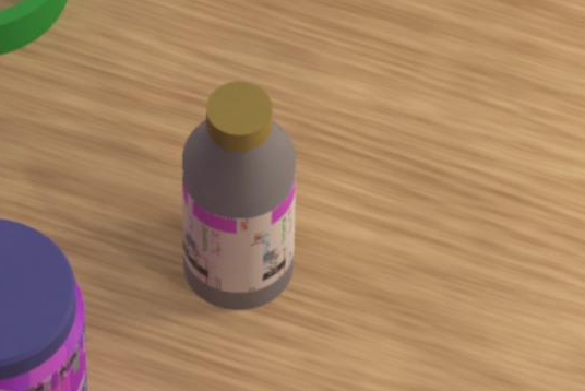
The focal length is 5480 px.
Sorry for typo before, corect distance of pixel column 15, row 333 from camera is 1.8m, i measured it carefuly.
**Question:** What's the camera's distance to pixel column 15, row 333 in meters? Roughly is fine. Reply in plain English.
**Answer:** The stated value is 1.8m.

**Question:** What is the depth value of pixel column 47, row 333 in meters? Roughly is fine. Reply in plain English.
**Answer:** It's 1.8m away.

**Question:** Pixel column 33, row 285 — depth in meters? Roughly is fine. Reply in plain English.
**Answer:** 1.8m from the camera.

